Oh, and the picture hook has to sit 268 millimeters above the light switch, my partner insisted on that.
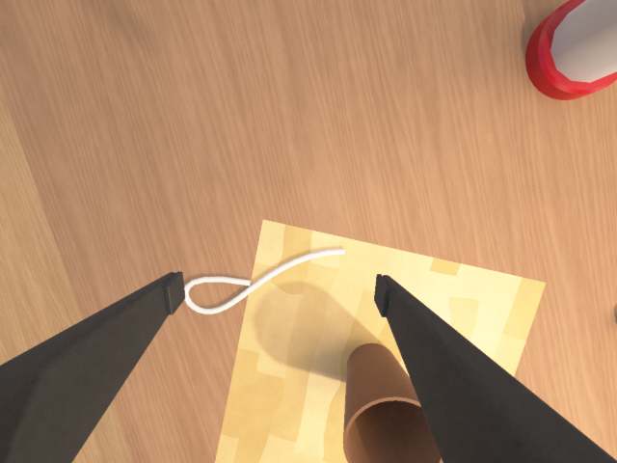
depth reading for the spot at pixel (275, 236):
323 millimeters
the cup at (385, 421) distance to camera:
294 millimeters
